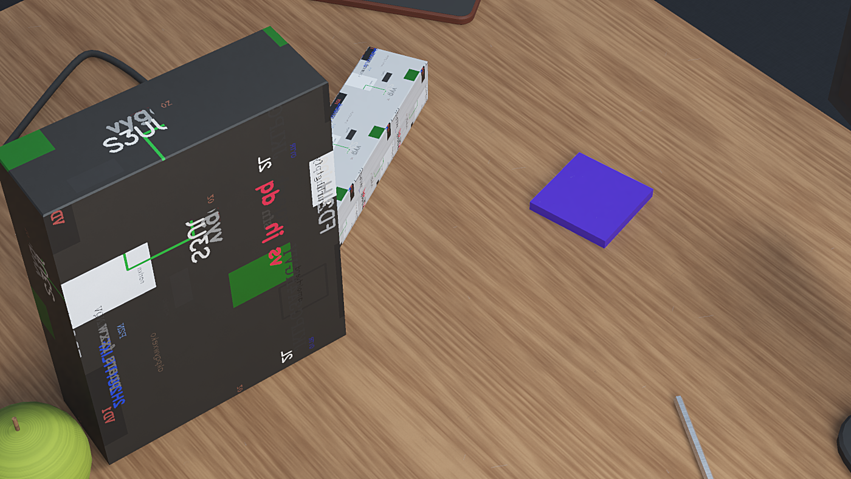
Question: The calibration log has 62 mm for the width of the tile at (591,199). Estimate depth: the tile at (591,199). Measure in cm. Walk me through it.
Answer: Physical size ≈ 6.2 cm (given)
Opposite edges: (553, 179), (630, 219)
Apparent size = √((630 - 553)² + (219 - 179)²) = 87 px
Focal length ≈ 1580 px
Distance = focal length × physical size / apparent size = 1580 × 6.2 / 87 = 112.6 cm
